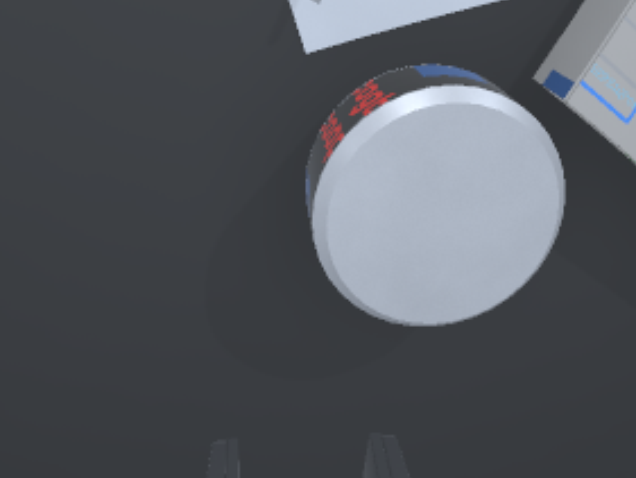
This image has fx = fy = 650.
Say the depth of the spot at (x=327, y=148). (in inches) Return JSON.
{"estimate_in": 8}
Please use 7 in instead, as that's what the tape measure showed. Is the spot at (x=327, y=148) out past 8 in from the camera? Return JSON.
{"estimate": false}
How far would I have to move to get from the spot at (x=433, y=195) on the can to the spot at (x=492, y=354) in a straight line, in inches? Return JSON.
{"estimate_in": 4}
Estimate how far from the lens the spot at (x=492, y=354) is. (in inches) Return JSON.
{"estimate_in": 10}
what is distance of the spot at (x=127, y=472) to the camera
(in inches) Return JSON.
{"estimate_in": 10}
